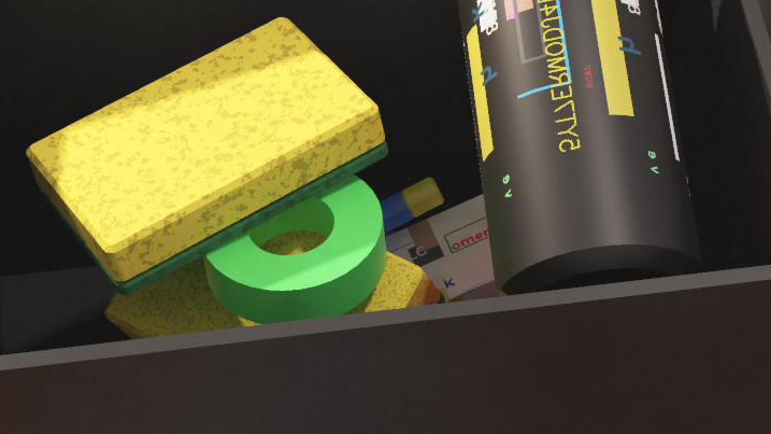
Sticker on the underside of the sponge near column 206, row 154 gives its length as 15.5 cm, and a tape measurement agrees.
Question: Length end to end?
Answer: 15.5 cm

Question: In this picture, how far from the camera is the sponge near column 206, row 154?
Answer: 122.5 cm

